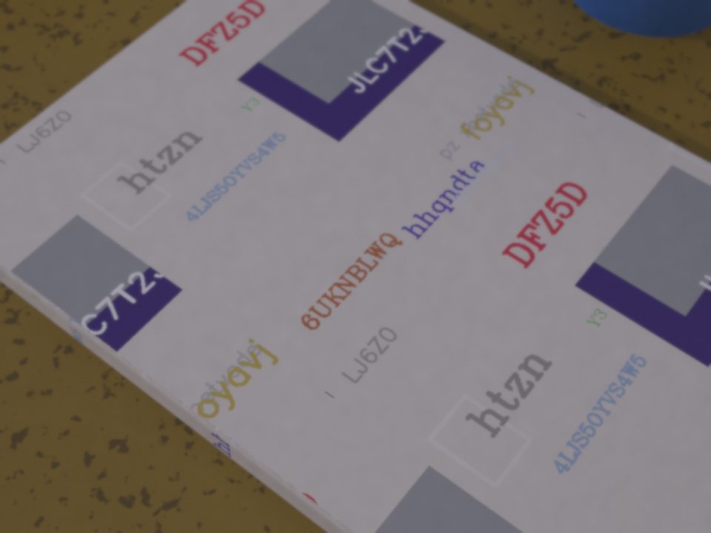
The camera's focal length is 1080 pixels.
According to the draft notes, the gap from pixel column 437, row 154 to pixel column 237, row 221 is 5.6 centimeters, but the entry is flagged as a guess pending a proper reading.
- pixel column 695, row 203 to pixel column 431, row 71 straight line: 9 centimeters.
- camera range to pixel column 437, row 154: 32 centimeters.
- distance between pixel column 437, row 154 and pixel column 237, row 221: 6.3 centimeters.
